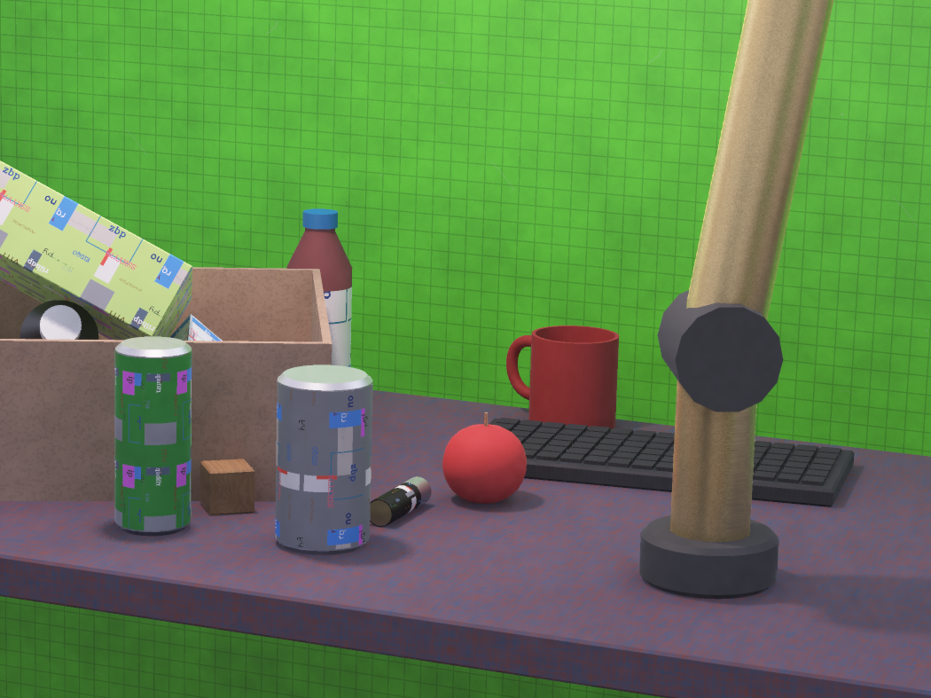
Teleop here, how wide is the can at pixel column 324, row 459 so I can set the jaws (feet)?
0.2ft

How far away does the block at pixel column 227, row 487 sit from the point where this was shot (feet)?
6.2ft

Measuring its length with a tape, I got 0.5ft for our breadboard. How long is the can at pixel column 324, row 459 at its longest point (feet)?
0.4ft

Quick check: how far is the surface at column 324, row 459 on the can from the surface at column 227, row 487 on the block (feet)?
0.4ft

